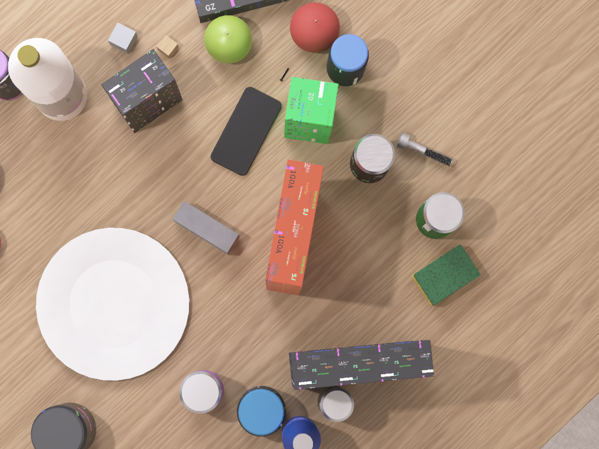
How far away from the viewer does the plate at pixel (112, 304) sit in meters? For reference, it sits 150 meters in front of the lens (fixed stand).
It looks closer to 2.23 meters, so I'd double-check that 150 meters.

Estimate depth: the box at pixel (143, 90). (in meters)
2.09 meters

